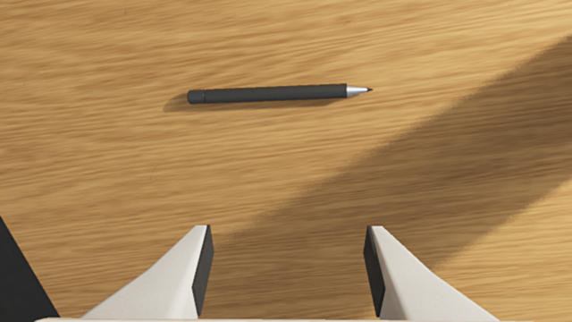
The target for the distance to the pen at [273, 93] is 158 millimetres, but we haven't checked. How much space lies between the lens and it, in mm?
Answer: 210
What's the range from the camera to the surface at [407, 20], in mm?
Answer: 199
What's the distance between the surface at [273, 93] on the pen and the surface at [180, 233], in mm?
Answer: 121
